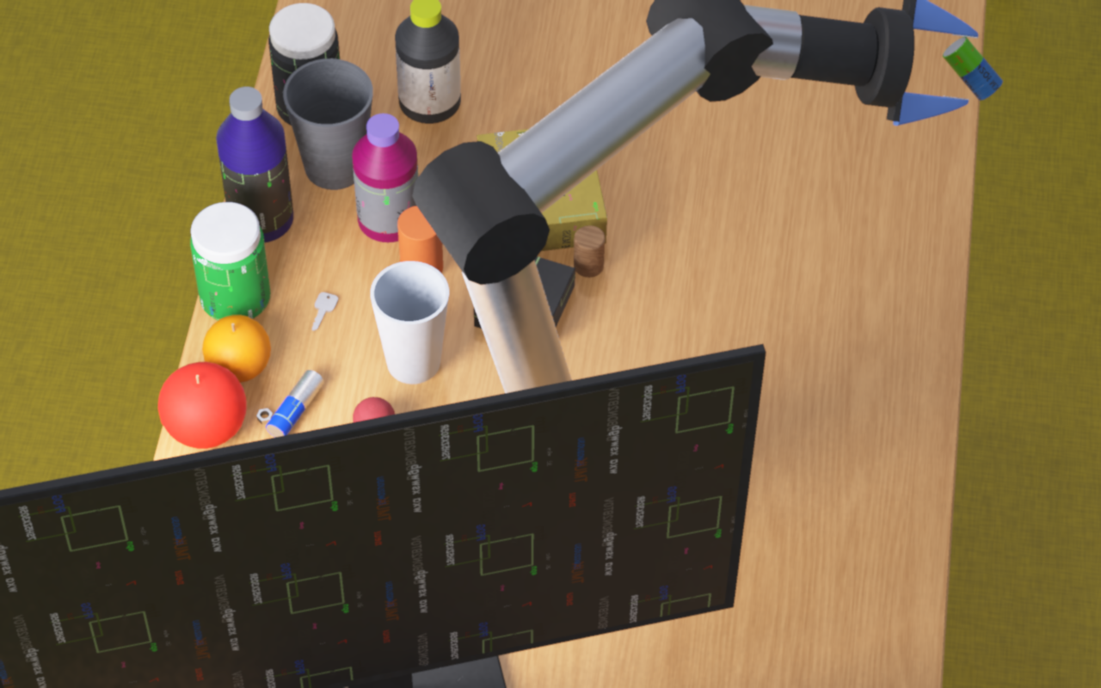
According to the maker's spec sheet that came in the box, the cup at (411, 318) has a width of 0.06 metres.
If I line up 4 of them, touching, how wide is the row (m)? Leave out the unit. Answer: 0.24
